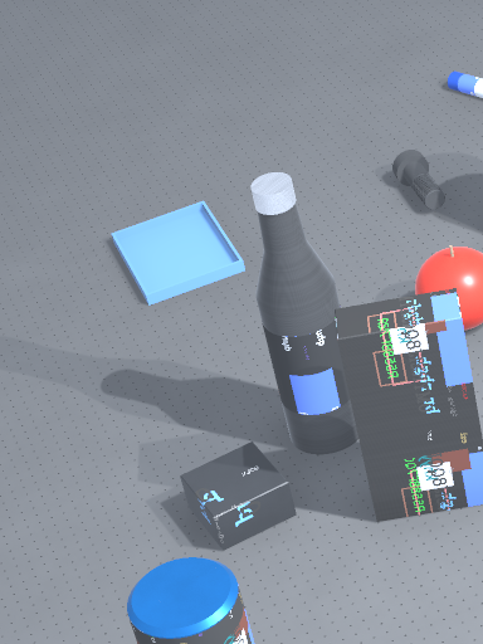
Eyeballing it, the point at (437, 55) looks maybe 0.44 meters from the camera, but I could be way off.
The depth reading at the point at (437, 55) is 2.06 meters.
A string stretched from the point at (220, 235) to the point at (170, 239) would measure 0.05 meters.
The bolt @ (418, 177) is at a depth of 1.84 meters.
